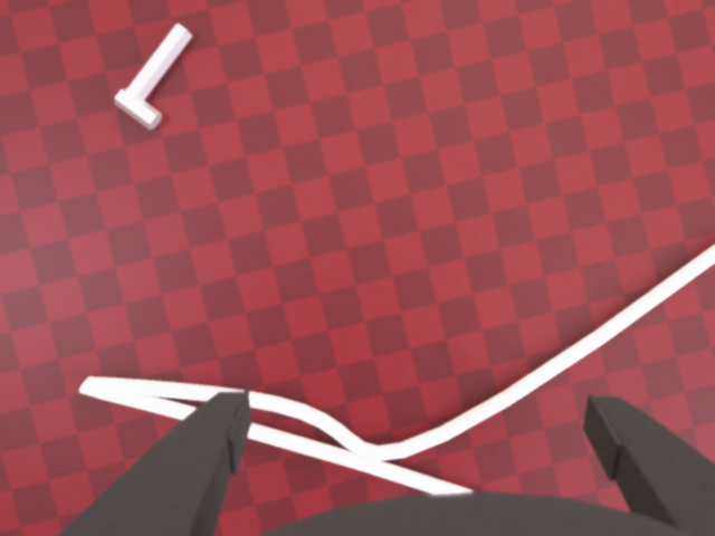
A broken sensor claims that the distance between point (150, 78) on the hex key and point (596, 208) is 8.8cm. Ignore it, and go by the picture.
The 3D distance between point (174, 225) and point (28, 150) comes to 5.9cm.
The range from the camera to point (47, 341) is 21.9cm.
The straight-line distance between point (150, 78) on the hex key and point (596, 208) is 17cm.
